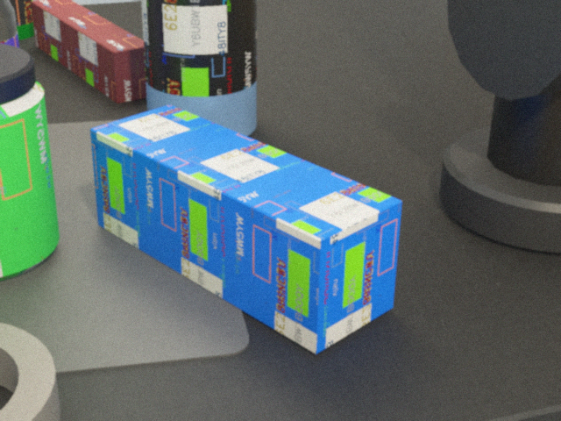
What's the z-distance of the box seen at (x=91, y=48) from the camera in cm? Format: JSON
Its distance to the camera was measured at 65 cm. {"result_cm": 65}
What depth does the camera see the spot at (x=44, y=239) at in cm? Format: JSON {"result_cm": 43}
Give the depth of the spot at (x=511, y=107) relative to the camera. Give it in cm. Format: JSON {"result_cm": 46}
